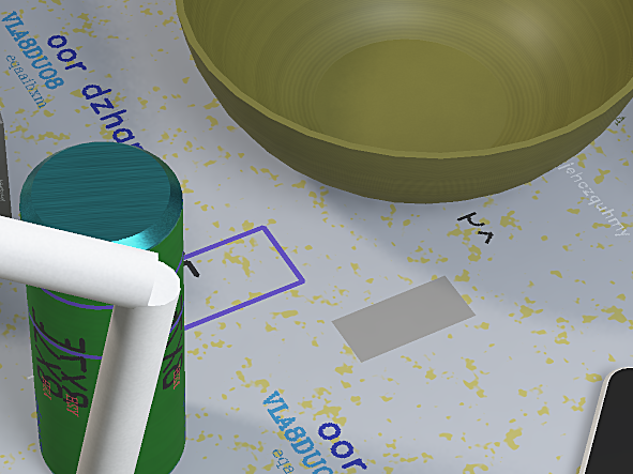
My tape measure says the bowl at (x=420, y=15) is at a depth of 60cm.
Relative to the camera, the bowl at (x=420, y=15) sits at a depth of 60cm.
